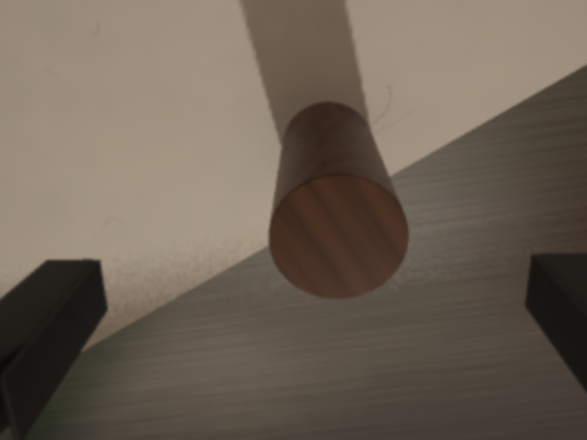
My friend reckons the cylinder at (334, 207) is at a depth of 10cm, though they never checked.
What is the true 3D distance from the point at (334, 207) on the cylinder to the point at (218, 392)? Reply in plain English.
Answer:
A straight line from the point at (334, 207) on the cylinder to the point at (218, 392) would be 15.1cm long.
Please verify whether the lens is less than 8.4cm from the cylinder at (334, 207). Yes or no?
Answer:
No.
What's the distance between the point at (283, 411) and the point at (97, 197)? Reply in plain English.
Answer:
The direct distance between the point at (283, 411) and the point at (97, 197) works out to 12.5cm.
